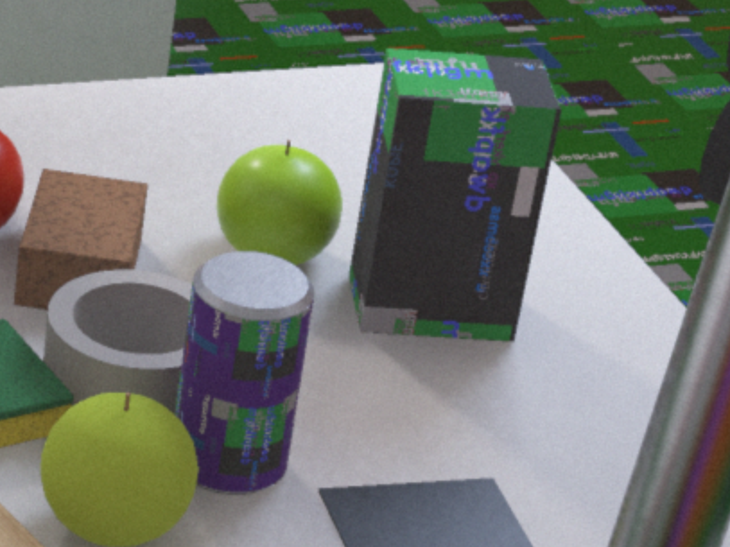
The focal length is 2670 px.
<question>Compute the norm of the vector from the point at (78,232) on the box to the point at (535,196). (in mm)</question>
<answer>275 millimeters.</answer>
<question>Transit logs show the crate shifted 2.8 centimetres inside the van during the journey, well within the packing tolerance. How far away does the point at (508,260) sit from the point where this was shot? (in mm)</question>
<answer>1623 millimeters.</answer>
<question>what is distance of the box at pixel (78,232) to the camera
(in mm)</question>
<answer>1610 millimeters.</answer>
